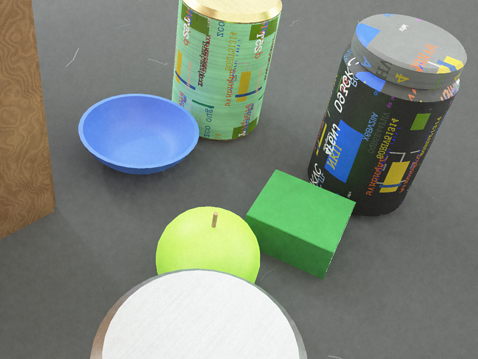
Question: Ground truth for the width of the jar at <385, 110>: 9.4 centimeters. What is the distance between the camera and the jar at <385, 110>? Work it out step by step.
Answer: True span = 9.4 cm, as given
Opposite edges: (332, 89), (433, 139)
Span in pixels = √((433 − 332)² + (139 − 89)²) = 113 px
Focal length ≈ 550 px
Distance from the camera = focal length × true span / span in pixels = 550 × 9.4 / 113 = 45.8 cm
